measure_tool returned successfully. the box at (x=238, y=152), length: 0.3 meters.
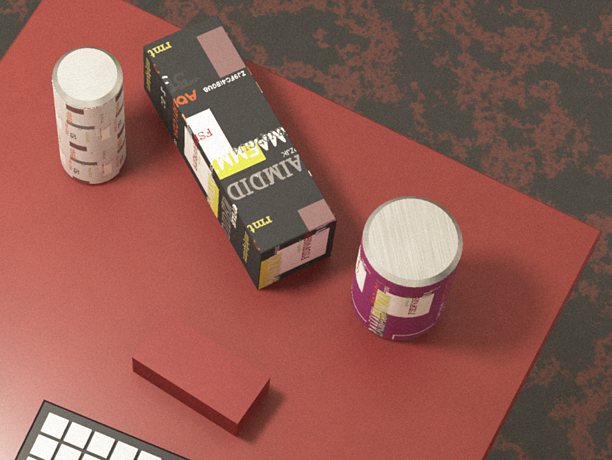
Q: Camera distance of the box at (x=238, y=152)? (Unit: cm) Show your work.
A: Actual span = 30.0 cm (from the question)
Endpoints: (172, 33), (304, 268)
Apparent span = sqrt((304 - 172)**2 + (268 - 33)**2) = 270 px
Focal length ~ 1990 px
Distance from the camera = focal length * actual span / apparent span = 1990 * 30.0 / 270 = 221.1 cm
